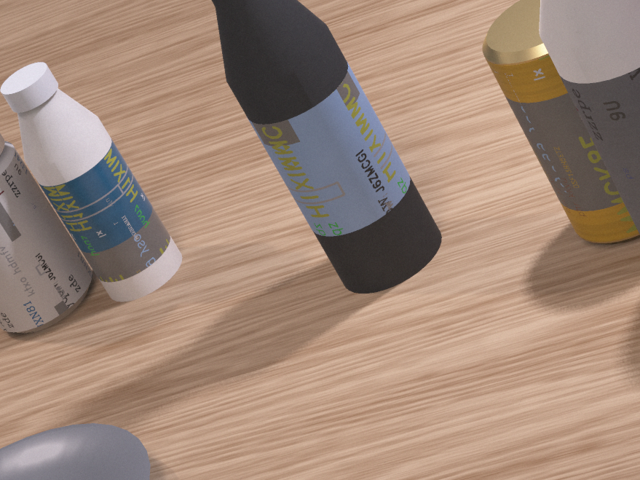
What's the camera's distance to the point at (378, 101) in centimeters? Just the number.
166
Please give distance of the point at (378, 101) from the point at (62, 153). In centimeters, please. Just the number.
21
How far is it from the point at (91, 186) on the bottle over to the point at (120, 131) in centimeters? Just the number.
24
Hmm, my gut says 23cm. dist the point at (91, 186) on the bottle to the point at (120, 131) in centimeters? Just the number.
24
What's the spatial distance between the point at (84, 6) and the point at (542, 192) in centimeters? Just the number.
62
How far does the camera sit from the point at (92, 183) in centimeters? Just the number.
156
